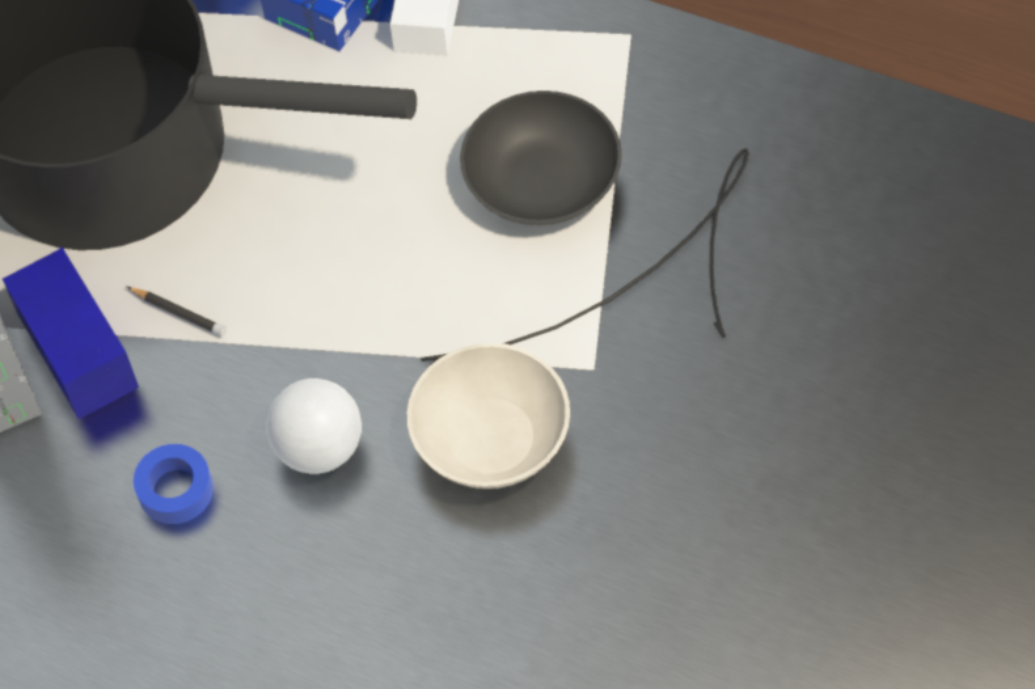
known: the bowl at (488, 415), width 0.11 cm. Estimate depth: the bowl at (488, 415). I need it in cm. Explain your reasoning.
0.11 cm can't be right, so I'll go by the picture.
Actual size ≈ 11.3 cm
Opposite edges: (408, 415), (569, 415)
Apparent size = 569 - 408 = 161 px
Focal length ≈ 2410 px
Distance = focal length × actual size / apparent size = 2410 × 11.3 / 161 = 169.1 cm
